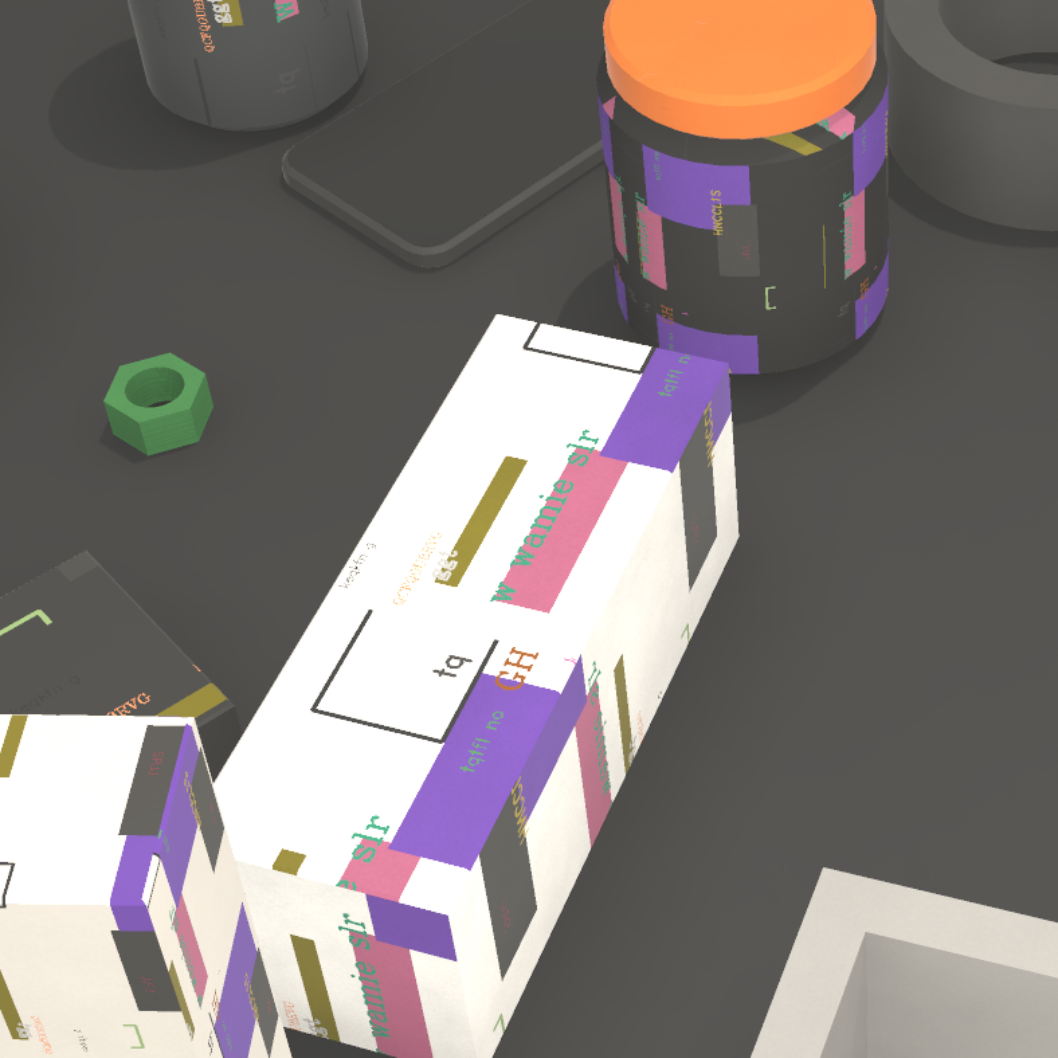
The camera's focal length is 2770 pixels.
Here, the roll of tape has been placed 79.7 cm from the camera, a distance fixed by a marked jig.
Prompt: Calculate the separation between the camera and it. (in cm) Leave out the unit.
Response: 79.7

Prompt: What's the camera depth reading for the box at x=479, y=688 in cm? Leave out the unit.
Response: 61.9

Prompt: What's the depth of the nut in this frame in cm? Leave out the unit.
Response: 77.1

